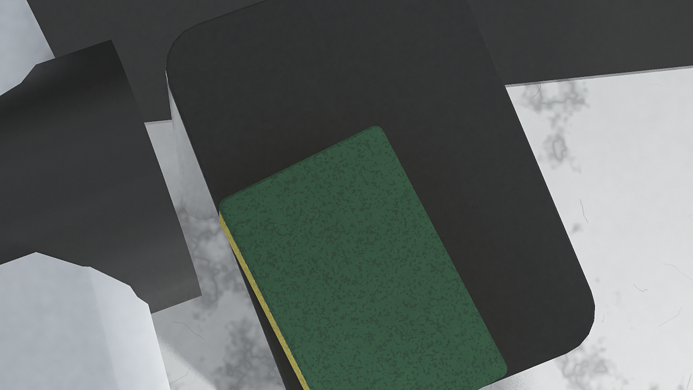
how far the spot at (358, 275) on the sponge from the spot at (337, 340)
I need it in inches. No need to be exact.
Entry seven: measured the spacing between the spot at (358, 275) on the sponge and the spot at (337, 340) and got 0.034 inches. About 1 inch, going by the photo. Is 0.034 inches a typo?
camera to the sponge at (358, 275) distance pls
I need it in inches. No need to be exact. 21 inches.
